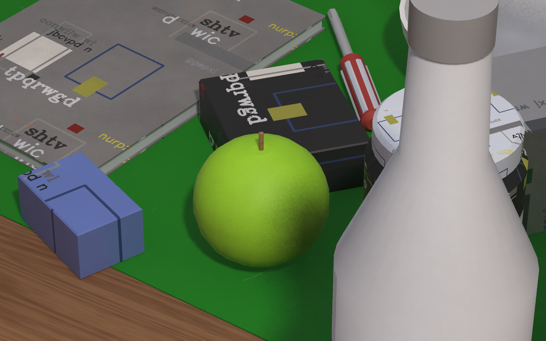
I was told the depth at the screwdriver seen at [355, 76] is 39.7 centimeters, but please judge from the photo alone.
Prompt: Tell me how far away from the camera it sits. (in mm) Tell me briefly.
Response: The depth is 1123 millimeters.

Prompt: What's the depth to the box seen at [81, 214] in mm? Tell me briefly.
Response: The box seen at [81, 214] sits about 994 millimeters away.

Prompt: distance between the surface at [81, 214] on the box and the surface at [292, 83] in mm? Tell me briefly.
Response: My estimate is 162 millimeters.

